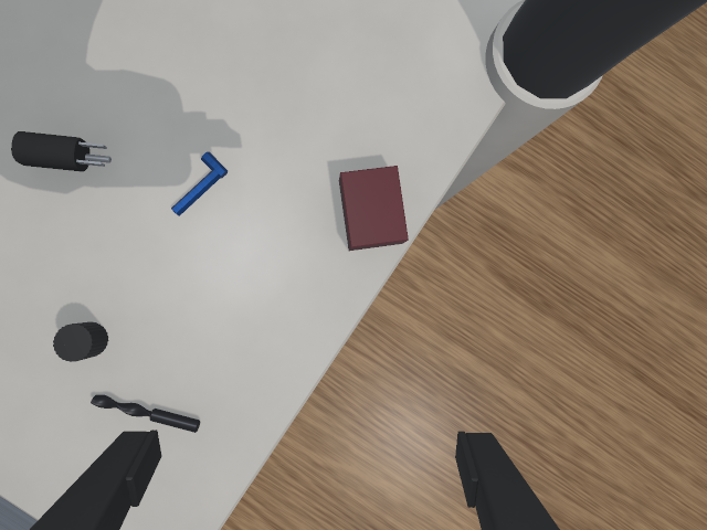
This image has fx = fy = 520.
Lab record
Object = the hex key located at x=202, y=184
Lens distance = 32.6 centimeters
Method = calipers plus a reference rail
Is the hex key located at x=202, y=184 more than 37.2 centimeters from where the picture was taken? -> no
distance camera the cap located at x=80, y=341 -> Depth: 29.8 centimeters.
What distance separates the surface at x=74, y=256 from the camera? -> Depth: 32.4 centimeters.
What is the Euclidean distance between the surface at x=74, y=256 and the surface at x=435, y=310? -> It comes to 65.3 centimeters.
